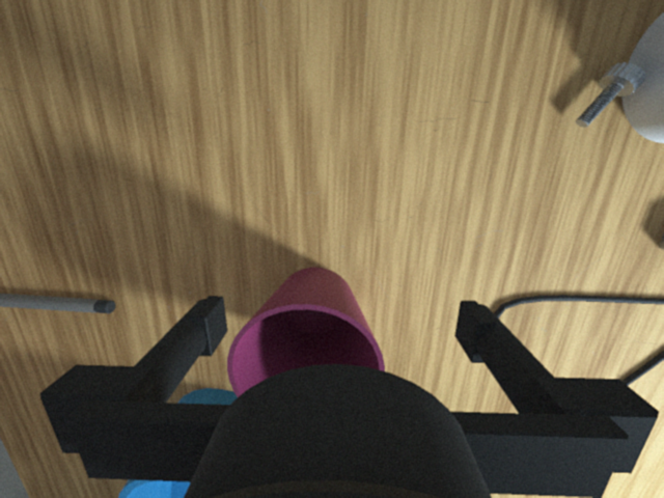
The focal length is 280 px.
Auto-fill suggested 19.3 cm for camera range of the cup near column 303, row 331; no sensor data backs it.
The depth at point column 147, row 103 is 18.9 cm.
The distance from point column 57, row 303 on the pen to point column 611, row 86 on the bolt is 41.6 cm.
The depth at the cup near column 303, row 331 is 23.9 cm.
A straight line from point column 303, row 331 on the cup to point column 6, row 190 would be 24.4 cm long.
